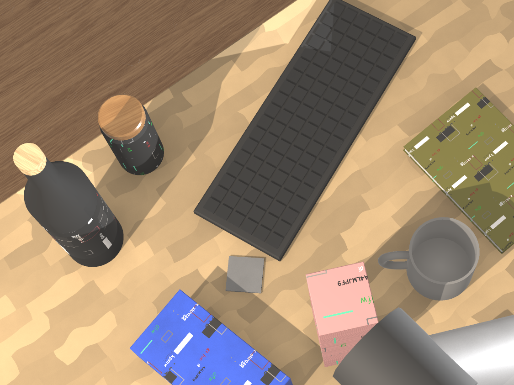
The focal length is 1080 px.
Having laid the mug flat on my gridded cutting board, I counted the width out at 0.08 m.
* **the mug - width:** 0.08 m
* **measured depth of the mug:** 1.24 m
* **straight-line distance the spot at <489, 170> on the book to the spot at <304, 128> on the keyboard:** 0.22 m
